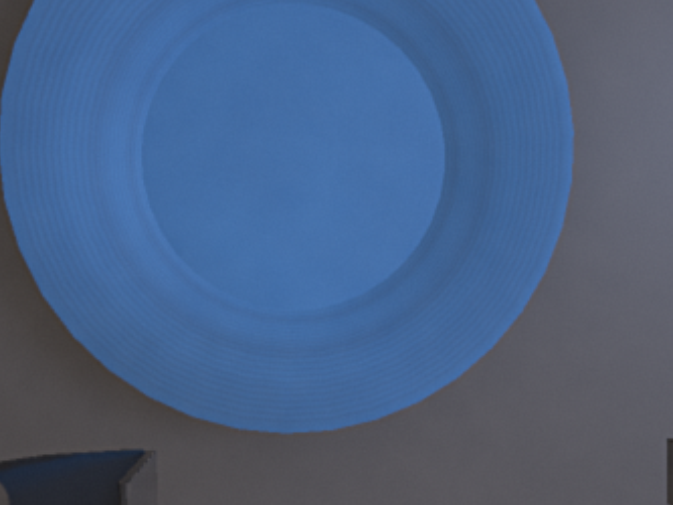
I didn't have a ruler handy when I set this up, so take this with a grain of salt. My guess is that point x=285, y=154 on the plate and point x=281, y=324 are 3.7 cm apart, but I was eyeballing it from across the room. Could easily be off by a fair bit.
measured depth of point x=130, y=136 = 19.7 cm
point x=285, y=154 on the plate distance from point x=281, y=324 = 5.1 cm
